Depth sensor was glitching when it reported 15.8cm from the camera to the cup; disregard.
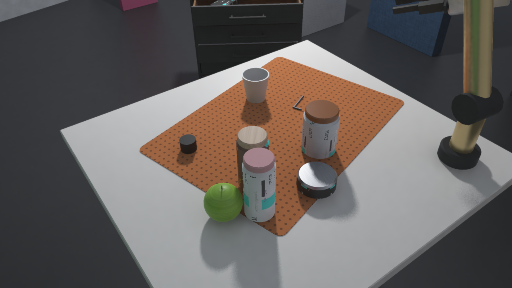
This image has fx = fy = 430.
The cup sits 112.1cm from the camera.
